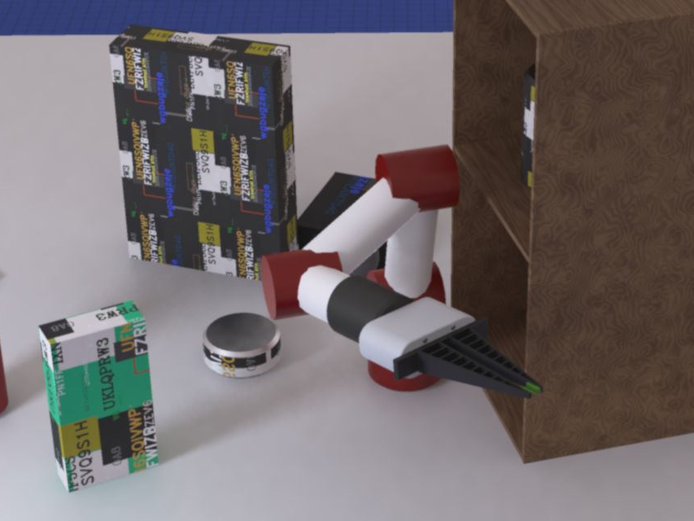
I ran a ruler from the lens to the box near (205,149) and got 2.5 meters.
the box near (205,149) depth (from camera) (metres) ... 2.5
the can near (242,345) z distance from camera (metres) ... 2.38
